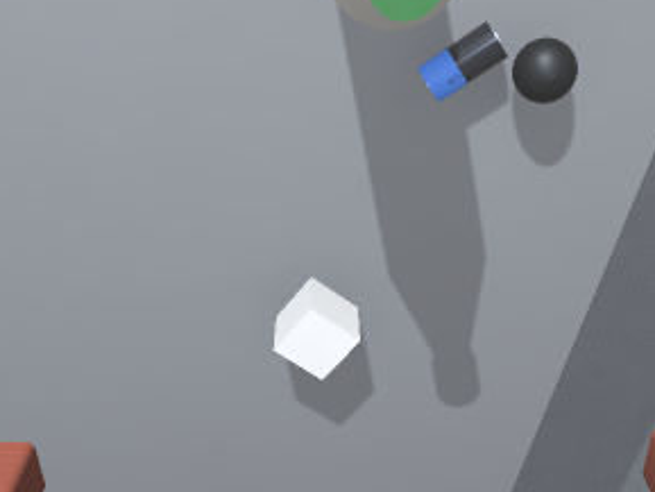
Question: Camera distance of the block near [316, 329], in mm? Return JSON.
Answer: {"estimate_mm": 575}

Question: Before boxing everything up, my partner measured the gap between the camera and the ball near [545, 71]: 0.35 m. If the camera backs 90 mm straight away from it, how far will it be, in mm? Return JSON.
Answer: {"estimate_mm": 440}

